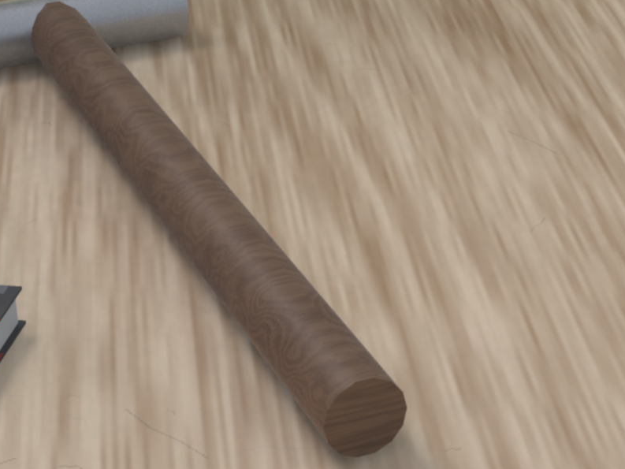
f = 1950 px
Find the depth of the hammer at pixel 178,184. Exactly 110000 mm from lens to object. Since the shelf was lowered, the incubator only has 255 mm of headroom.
It looks closer to 644 mm, so I'd double-check that 110000 mm.
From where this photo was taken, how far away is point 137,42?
813 mm
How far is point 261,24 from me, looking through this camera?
834 mm
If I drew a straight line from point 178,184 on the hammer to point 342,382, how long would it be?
137 mm
